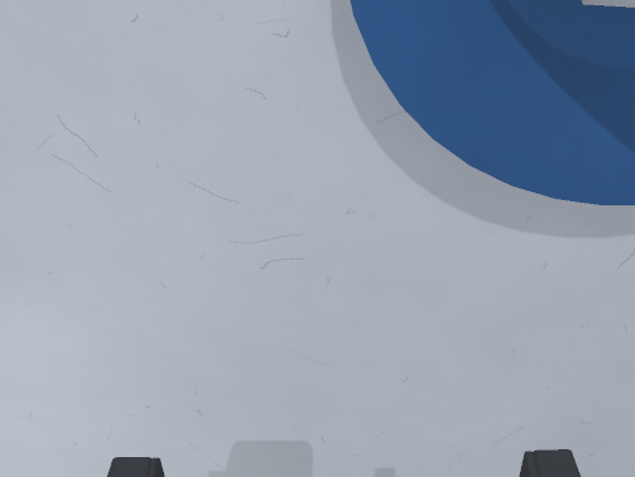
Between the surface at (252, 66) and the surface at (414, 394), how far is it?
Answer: ~14.8 centimeters
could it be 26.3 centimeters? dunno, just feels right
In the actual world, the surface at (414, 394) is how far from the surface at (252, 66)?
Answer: ~14.8 centimeters
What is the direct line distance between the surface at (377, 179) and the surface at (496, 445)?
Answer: ~14.3 centimeters
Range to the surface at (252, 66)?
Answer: ~21.8 centimeters
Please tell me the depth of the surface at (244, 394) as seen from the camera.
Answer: ~31.2 centimeters
